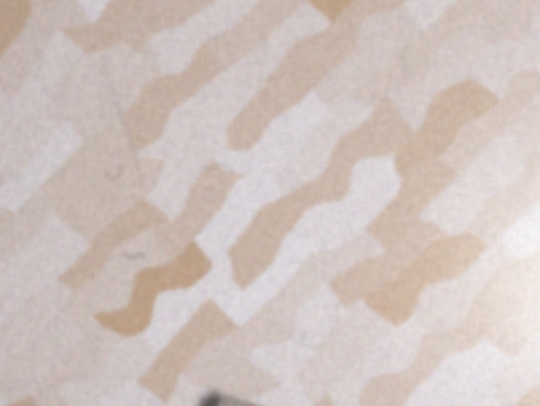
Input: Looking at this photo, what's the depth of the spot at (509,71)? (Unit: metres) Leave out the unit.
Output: 0.199
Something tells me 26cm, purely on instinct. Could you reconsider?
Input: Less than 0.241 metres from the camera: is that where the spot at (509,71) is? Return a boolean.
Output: True
